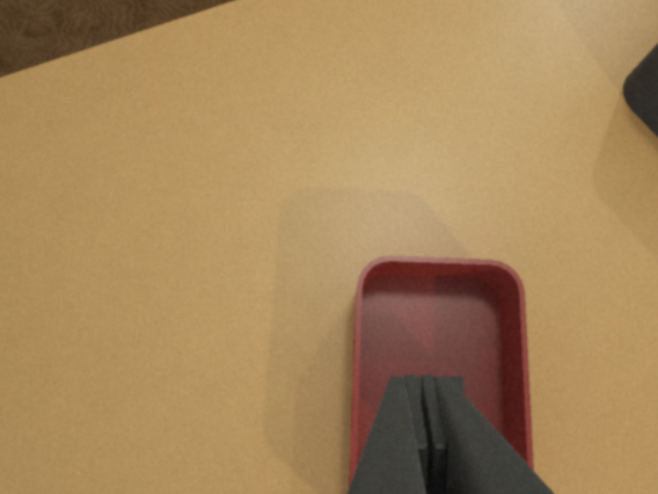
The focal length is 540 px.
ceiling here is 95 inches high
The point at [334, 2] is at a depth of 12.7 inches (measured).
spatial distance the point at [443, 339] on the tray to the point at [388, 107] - 5.2 inches
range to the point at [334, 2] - 12.7 inches
